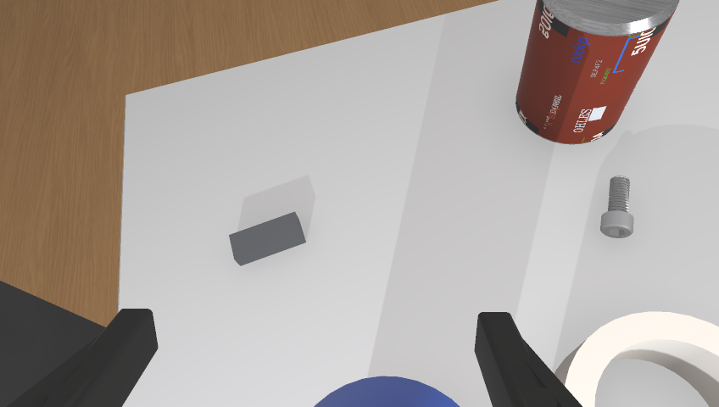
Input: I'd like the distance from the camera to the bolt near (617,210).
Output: 317 mm
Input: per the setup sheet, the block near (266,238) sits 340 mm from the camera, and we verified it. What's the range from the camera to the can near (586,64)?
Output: 287 mm
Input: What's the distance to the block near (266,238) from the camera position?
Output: 340 mm
